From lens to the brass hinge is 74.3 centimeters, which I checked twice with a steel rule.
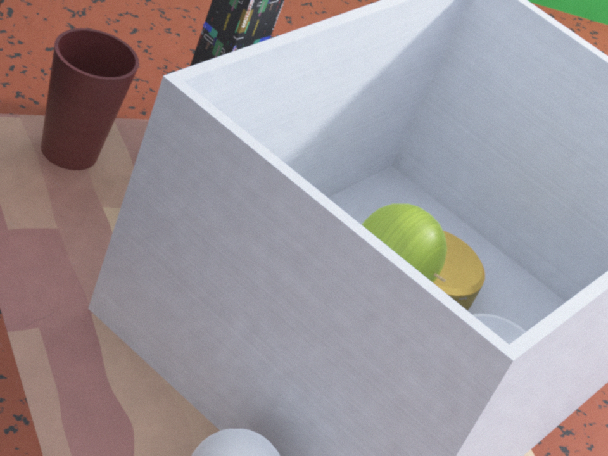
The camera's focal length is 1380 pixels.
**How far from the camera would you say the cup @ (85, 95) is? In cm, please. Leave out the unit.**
111

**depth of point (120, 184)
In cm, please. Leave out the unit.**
117.5

